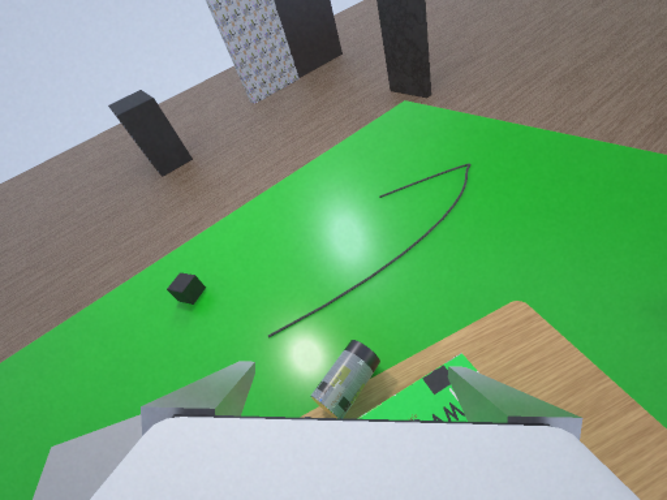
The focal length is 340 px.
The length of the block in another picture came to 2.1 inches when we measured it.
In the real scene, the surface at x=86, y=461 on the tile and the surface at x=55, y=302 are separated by 72 inches, point to point.
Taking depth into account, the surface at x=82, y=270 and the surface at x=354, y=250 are 79.4 inches apart.
